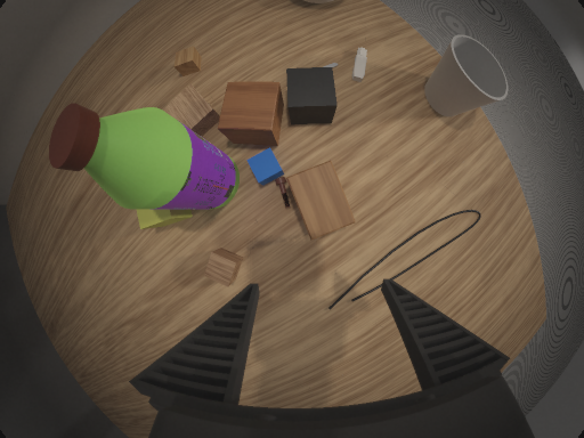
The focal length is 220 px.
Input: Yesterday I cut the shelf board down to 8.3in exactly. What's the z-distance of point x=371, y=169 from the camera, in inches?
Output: 9.1
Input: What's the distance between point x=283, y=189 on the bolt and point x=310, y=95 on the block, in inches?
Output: 3.9
